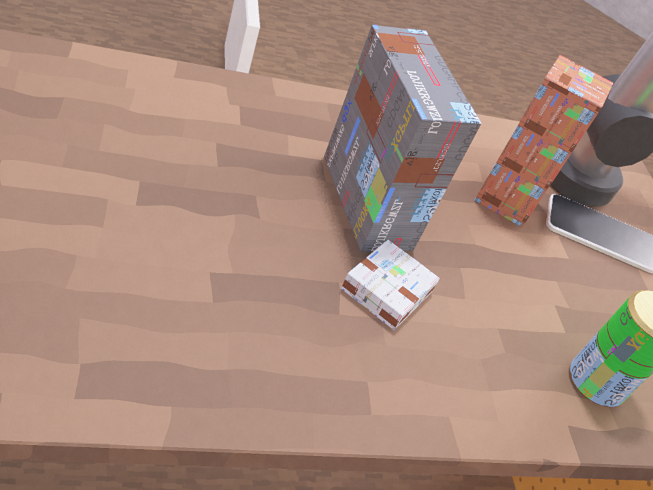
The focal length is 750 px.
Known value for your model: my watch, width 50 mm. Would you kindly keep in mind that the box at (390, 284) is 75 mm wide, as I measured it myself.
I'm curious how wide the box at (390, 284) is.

75 mm

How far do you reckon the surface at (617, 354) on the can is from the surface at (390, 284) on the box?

237 mm

